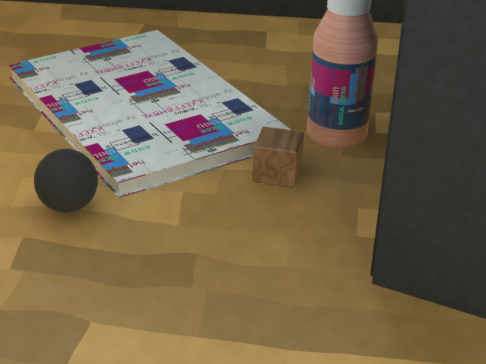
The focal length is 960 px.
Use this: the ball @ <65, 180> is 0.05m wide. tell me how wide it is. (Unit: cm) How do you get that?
Actual size = 5.0 cm (from the question)
So the width is 5.0 cm.
